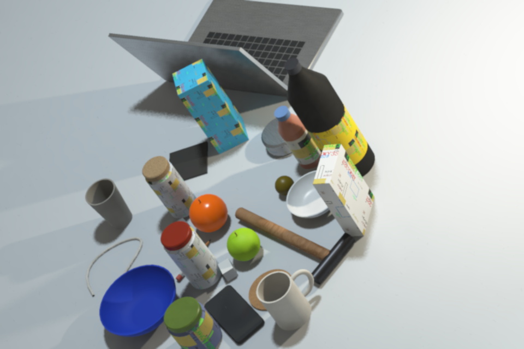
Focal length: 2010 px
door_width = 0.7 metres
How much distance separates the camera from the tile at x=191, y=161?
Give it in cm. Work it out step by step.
True span ≈ 7.6 cm
Endpoints: (174, 167), (207, 157)
Span in pixels = √((207 − 174)² + (167 − 157)²) = 34 px
Depth = focal length × true span / span in pixels = 2010 × 7.6 / 34 = 449.3 cm
